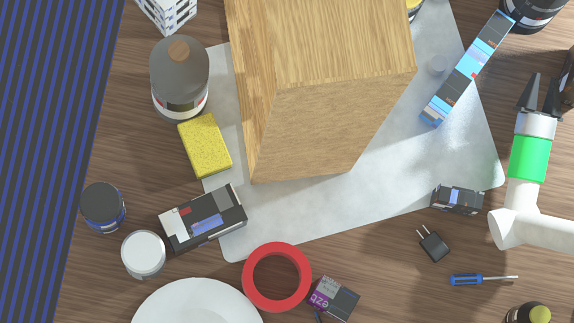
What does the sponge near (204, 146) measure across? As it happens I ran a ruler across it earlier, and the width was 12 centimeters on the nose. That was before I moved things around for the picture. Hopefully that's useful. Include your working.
Real size = 12.0 cm (your figure)
So the width is 12.0 cm.
